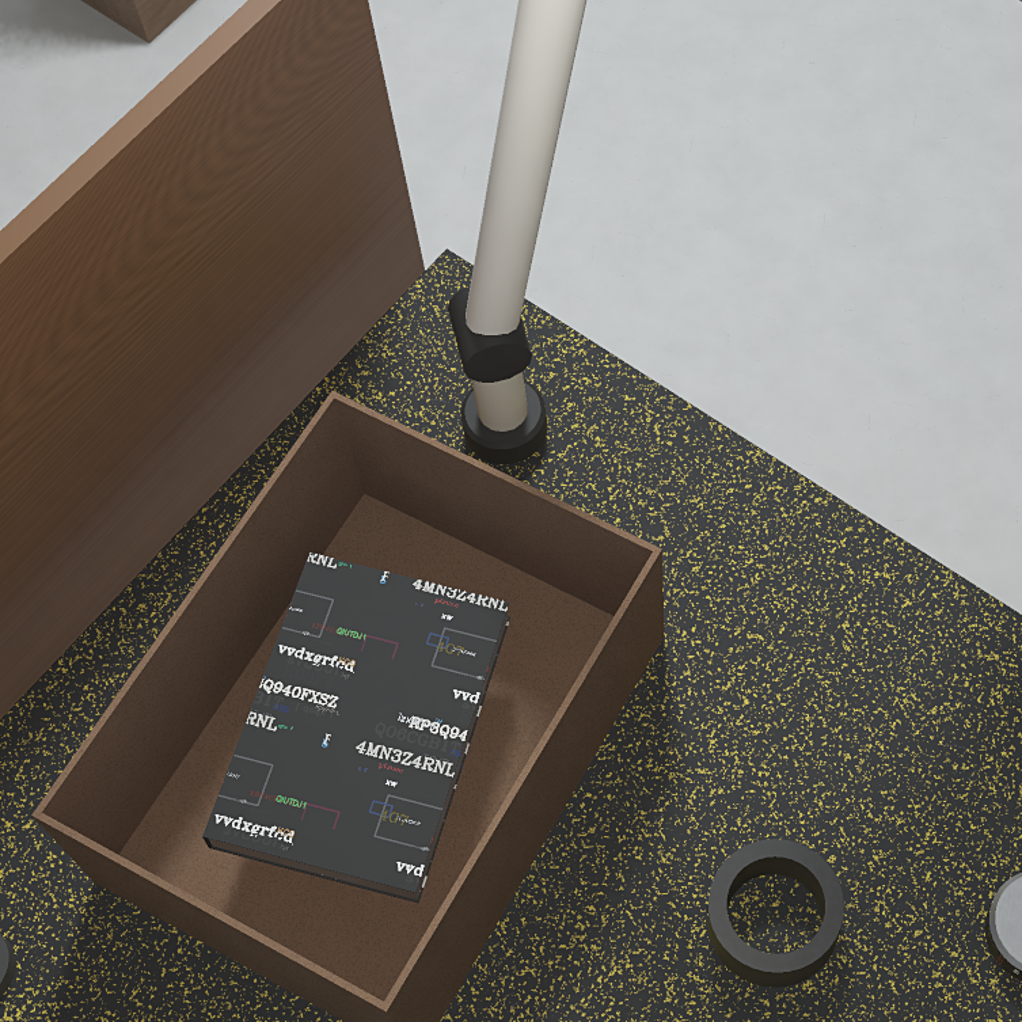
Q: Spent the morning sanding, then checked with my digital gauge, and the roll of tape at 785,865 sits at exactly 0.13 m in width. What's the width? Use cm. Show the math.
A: True span = 13.0 cm, as given
There's nothing to calculate: the width is 13.0 cm.
